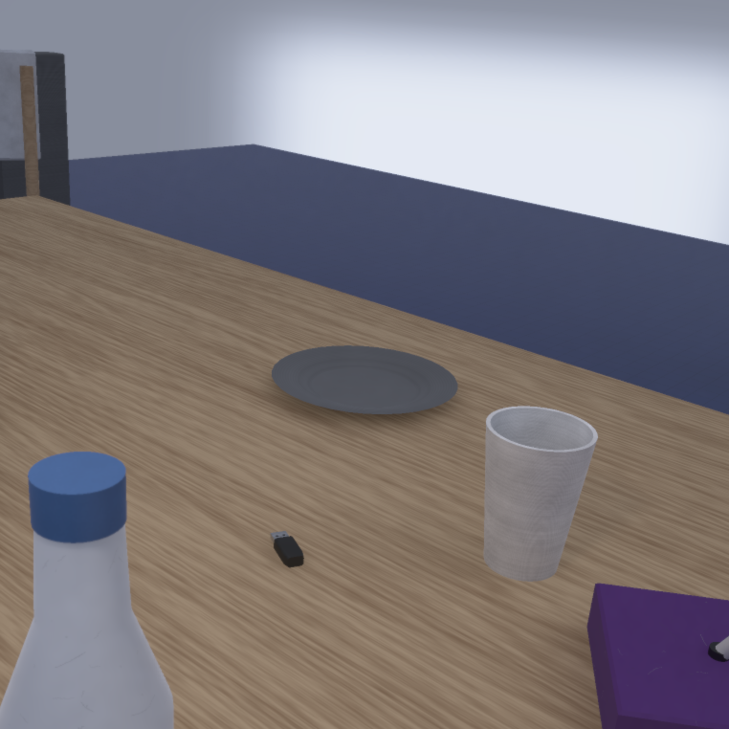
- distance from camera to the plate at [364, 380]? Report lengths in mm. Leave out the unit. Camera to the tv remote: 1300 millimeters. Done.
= 1031
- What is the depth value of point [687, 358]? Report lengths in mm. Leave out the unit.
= 3191
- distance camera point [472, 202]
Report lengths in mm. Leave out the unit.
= 5396
